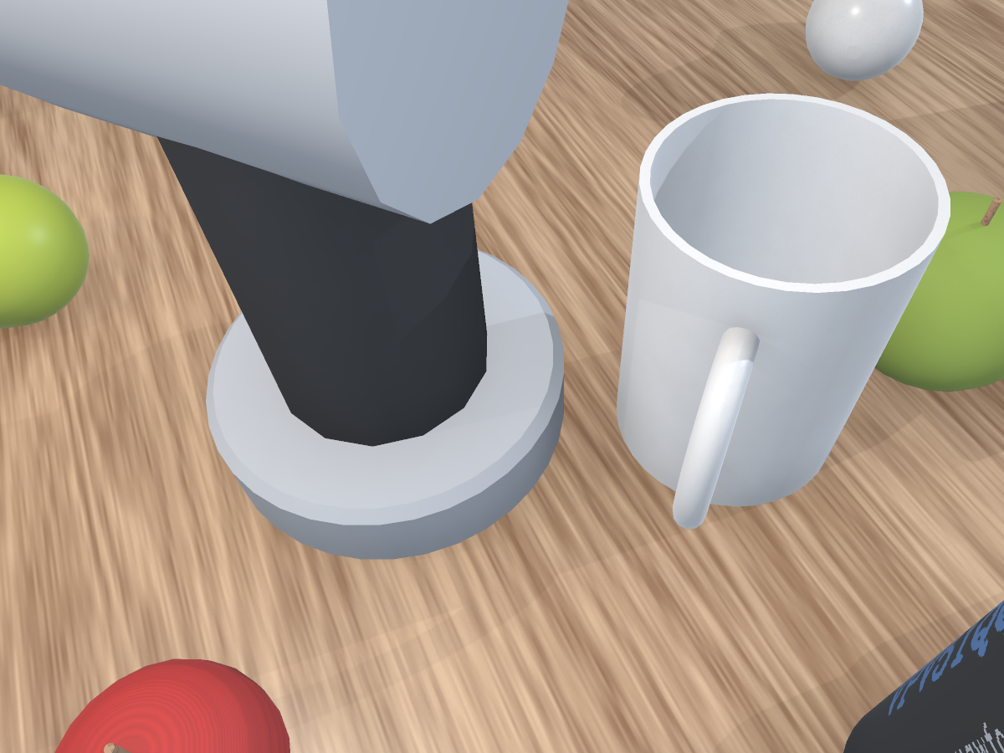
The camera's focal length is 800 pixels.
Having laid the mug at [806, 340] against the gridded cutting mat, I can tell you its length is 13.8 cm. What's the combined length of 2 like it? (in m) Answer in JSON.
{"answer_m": 0.276}

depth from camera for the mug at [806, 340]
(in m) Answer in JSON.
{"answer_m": 0.212}

